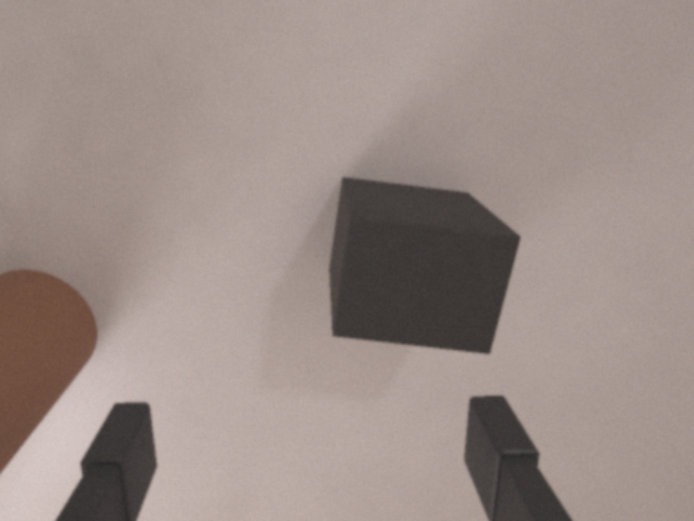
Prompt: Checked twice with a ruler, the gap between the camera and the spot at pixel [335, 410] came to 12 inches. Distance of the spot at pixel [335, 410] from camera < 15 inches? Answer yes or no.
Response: Yes.

